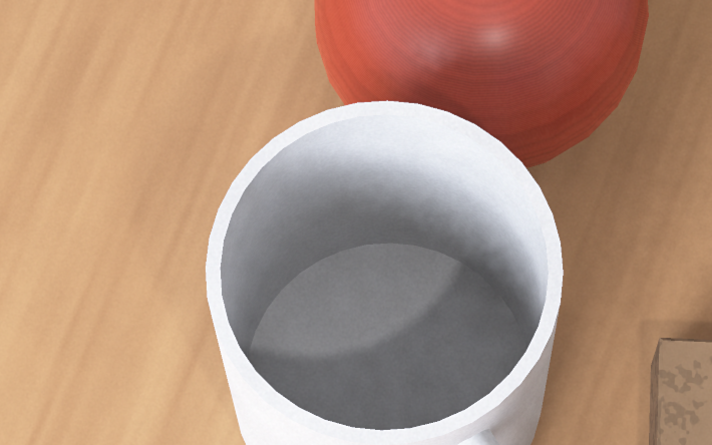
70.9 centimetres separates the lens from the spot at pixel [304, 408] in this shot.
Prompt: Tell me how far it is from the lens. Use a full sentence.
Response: The spot at pixel [304, 408] has a depth from the camera of 70.9 centimetres.

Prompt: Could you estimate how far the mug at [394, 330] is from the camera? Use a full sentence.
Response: Relative to the camera, the mug at [394, 330] sits at a depth of 71.4 centimetres.

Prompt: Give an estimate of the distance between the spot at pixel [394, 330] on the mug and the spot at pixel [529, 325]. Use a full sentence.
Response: Between the spot at pixel [394, 330] on the mug and the spot at pixel [529, 325], the distance is 3.8 centimetres.

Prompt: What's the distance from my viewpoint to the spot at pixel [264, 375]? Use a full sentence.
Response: Relative to the camera, the spot at pixel [264, 375] sits at a depth of 71.1 centimetres.

